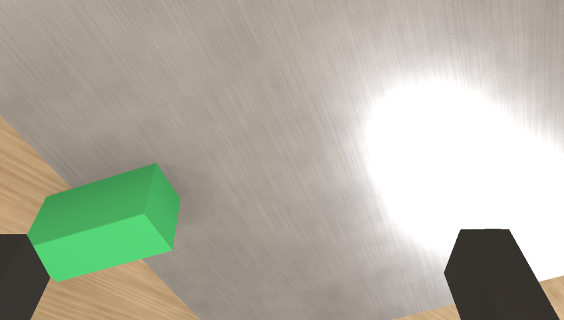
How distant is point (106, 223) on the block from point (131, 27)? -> 109 millimetres
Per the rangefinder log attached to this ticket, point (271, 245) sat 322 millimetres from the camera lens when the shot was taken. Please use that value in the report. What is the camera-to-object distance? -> 322 millimetres
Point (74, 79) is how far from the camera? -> 228 millimetres
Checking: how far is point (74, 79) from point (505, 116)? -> 245 millimetres
